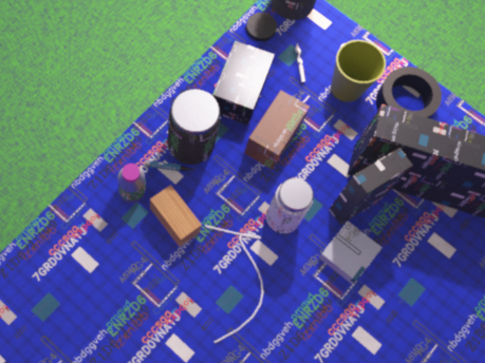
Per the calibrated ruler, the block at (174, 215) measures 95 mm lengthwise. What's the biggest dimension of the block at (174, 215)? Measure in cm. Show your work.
Physical size = 9.5 cm (from the question)
So the length is 9.5 cm.
